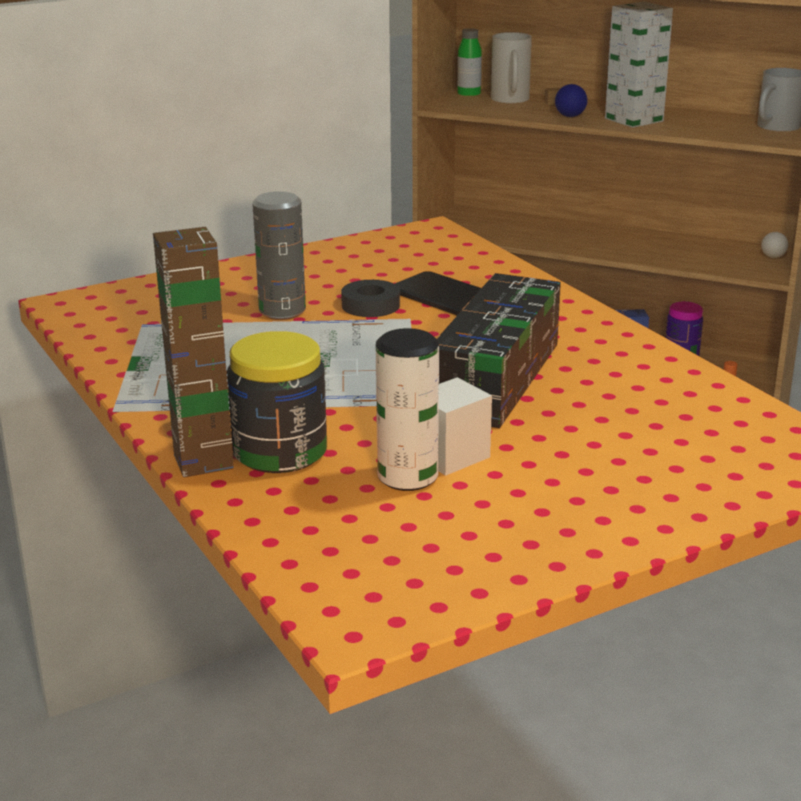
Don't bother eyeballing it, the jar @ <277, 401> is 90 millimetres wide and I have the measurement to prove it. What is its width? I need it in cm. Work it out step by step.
Actual span = 9.0 cm (as stated)
So the width is 9.0 cm.
